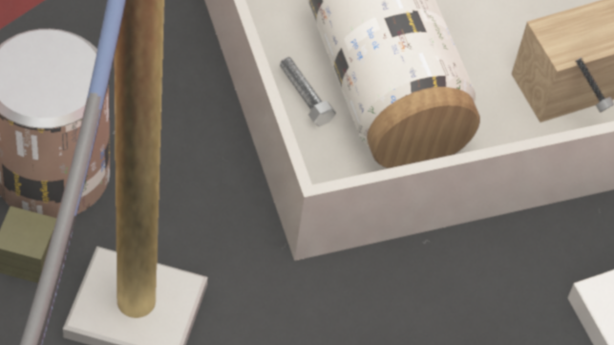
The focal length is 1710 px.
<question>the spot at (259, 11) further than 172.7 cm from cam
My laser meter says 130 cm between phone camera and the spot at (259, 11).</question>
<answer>No.</answer>
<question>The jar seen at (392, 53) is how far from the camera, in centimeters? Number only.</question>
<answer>118.1</answer>
